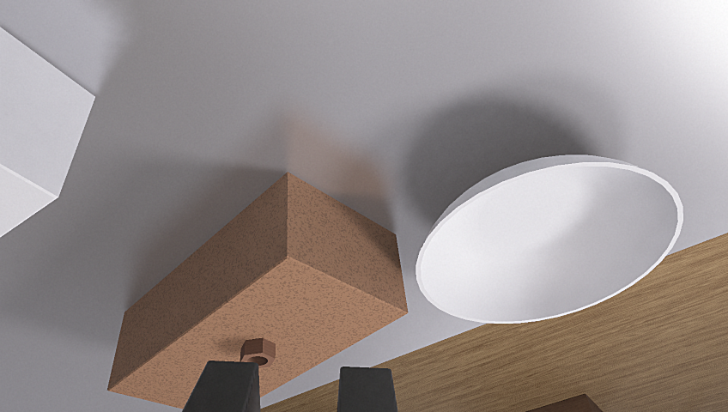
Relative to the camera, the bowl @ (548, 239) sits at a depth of 395 millimeters.
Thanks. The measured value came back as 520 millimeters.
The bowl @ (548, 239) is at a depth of 520 millimeters.
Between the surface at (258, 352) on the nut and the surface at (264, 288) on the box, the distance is 72 millimeters.
